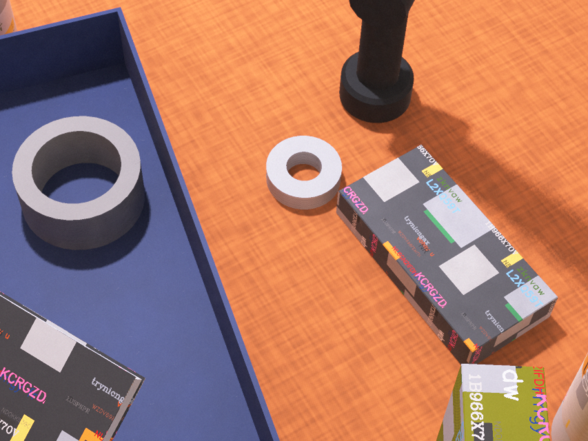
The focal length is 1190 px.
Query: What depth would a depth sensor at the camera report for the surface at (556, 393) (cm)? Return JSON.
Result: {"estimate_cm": 96.9}
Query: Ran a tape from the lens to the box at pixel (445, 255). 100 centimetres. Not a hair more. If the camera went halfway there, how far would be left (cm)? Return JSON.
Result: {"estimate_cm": 50}
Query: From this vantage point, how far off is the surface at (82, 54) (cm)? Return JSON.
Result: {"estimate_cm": 111.8}
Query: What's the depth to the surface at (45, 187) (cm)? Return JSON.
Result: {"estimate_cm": 106.8}
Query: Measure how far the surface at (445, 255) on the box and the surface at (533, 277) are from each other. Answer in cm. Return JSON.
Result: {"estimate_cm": 7.5}
